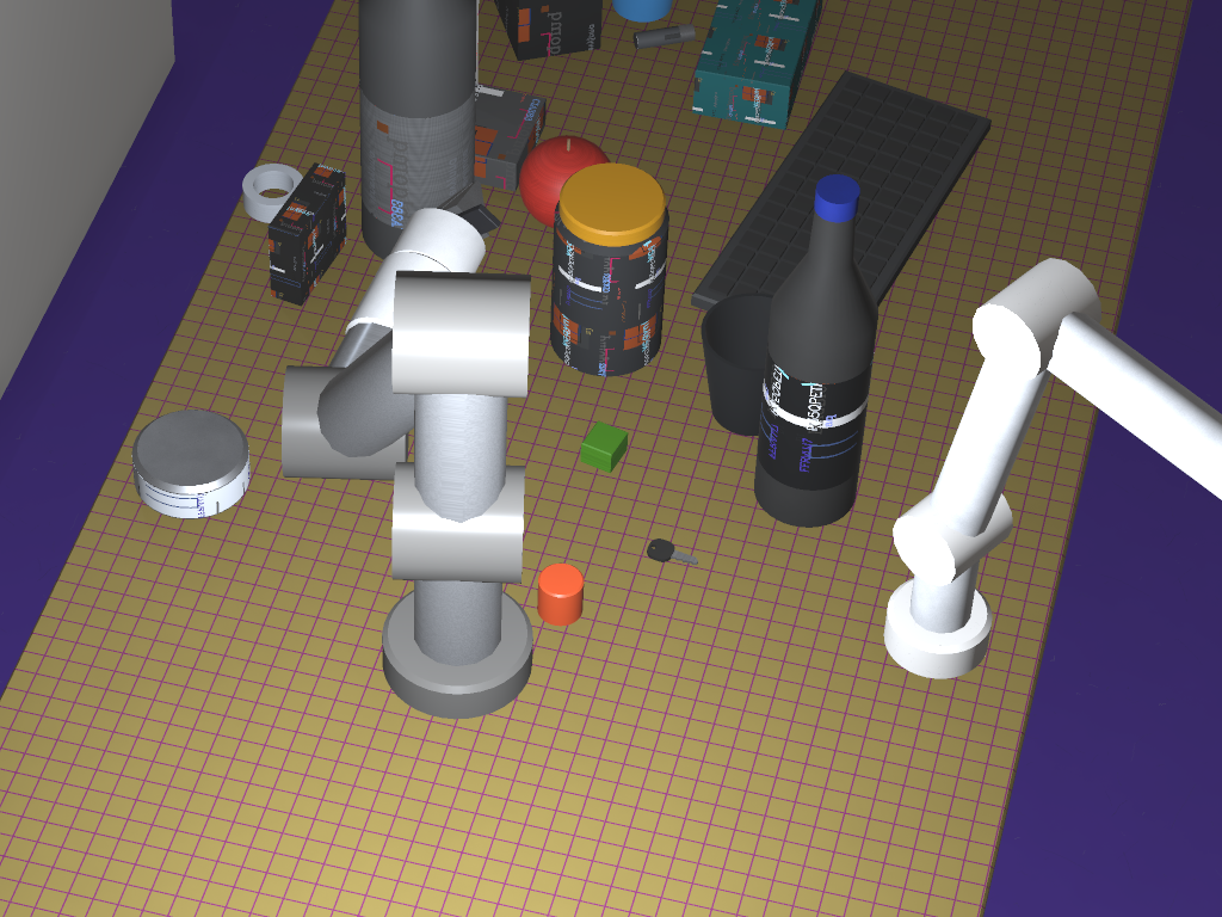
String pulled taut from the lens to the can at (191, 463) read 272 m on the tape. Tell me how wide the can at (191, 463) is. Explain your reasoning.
272 m can't be right, so I'll go by the picture.
Distance from the camera ≈ 271.9 cm
Endpoints: (133, 464), (248, 464)
Apparent span = 248 - 133 = 115 px
Focal length ≈ 3740 px
Physical span = distance from the camera × apparent span / focal length = 271.9 × 115 / 3740 = 8.4 cm
